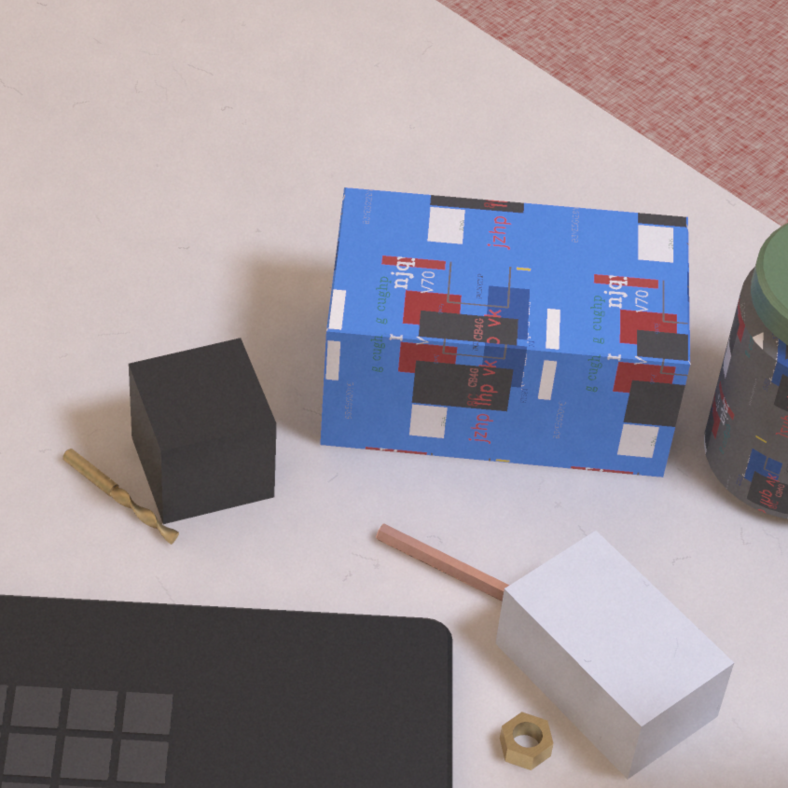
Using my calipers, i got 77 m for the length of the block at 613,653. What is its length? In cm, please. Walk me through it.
77 m can't be right, so I'll go by the picture.
Depth ≈ 78.7 cm
Edge pixels: (533, 570), (692, 733)
Apparent span = √((692 - 533)² + (733 - 570)²) = 228 px
Focal length ≈ 2290 px
True span = depth × apparent span / focal length = 78.7 × 228 / 2290 = 7.8 cm
